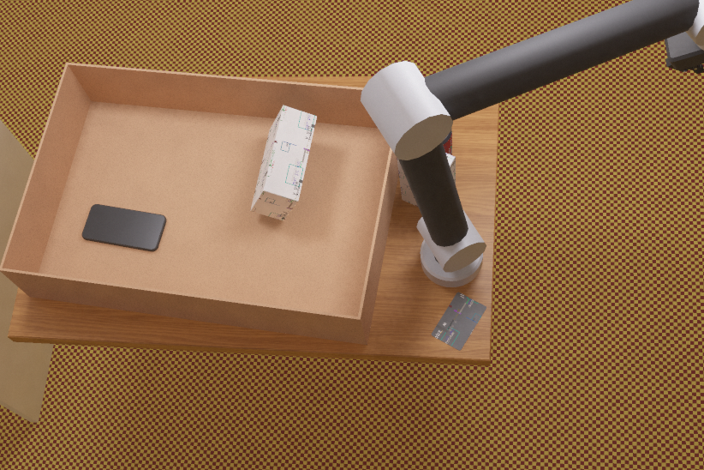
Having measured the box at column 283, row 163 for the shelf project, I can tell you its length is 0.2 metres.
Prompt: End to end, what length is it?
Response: 0.2 metres

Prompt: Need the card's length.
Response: 0.1 metres

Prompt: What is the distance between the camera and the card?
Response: 1.7 metres

